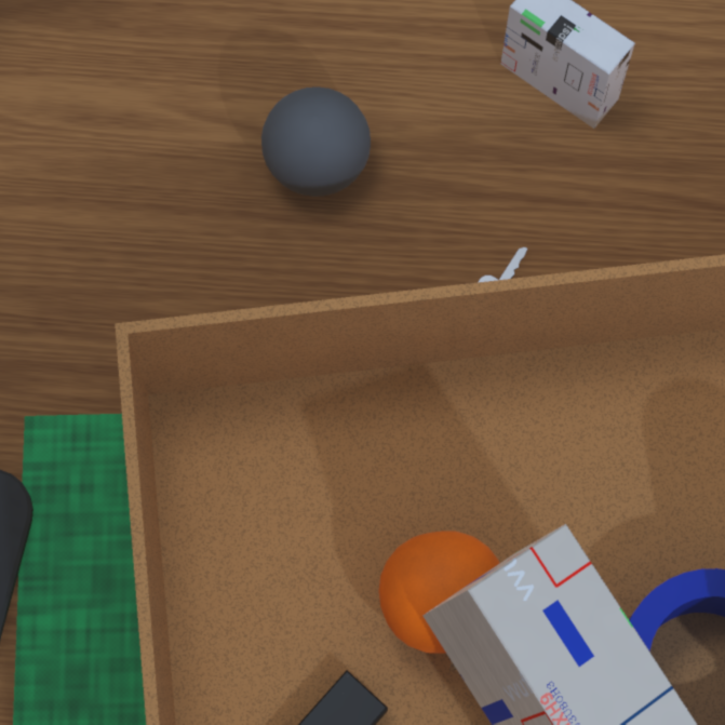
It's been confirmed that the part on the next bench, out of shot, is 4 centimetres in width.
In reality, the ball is 6 centimetres wide.
